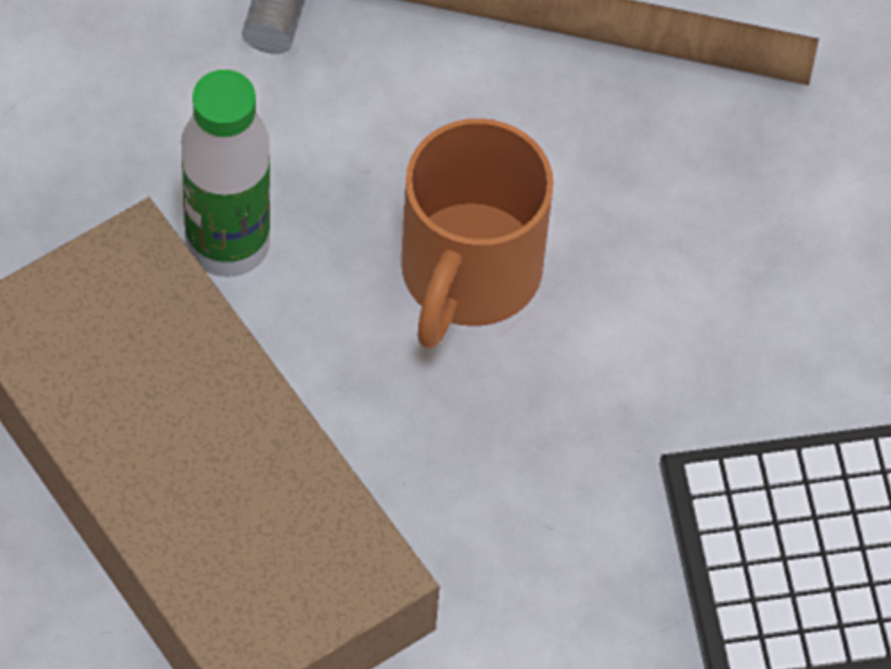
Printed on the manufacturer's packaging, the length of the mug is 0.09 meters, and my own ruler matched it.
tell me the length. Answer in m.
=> 0.09 meters.
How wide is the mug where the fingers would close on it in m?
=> About 0.06 meters.
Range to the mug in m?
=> About 1.66 meters.
